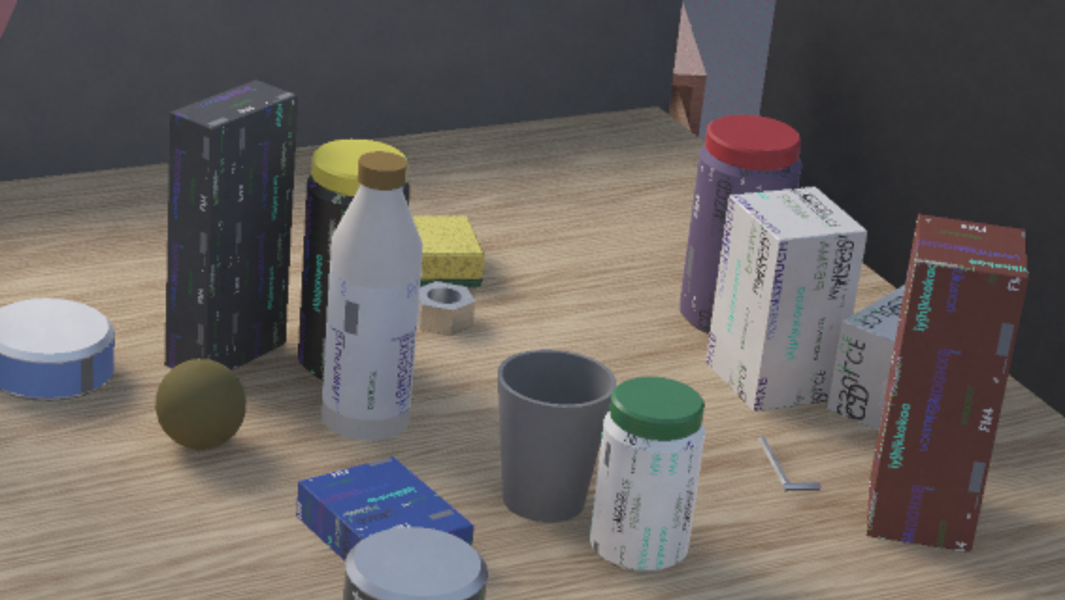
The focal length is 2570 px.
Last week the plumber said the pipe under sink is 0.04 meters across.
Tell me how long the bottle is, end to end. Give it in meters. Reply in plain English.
Maybe 0.19 meters.
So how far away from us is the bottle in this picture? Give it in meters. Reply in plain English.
It's 1.61 meters away.
